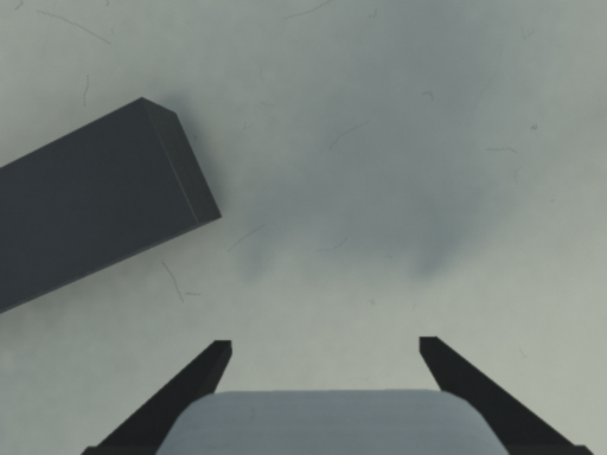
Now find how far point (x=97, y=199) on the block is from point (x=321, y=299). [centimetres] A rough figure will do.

approximately 10 centimetres

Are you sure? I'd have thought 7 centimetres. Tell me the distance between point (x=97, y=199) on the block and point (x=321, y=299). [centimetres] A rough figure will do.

approximately 10 centimetres

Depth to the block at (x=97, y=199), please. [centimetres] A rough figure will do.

approximately 14 centimetres

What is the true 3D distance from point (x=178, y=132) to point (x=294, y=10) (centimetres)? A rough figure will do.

approximately 7 centimetres

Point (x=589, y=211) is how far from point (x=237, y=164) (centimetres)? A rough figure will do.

approximately 15 centimetres

